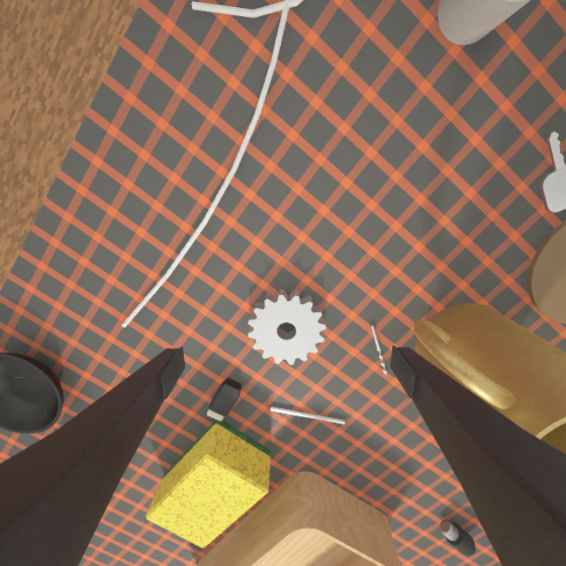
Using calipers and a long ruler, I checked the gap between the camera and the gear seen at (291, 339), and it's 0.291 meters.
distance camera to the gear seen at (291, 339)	0.291 meters
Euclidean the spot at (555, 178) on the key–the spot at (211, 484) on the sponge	0.448 meters
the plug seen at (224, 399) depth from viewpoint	0.32 meters
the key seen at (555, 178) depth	0.248 meters
